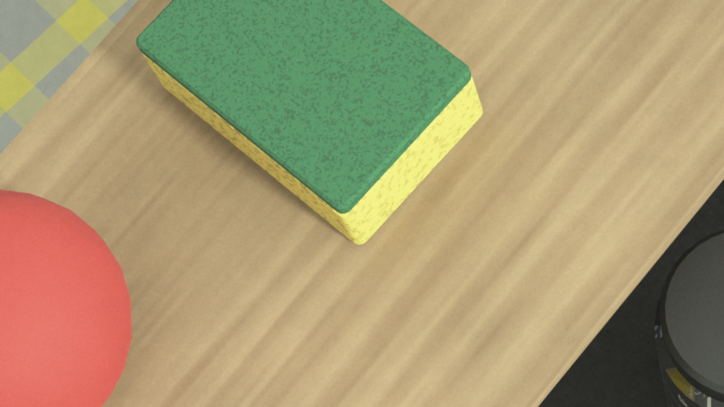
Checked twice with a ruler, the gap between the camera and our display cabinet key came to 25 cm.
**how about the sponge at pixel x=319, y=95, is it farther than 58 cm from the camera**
yes

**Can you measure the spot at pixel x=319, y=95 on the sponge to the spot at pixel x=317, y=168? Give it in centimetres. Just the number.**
2.5

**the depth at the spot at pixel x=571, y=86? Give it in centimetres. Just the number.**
71.3

